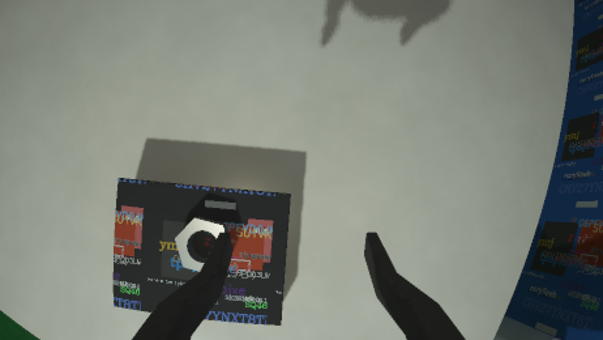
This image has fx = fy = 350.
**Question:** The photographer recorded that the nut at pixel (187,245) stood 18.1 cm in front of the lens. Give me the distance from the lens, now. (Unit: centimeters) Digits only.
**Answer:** 18.1

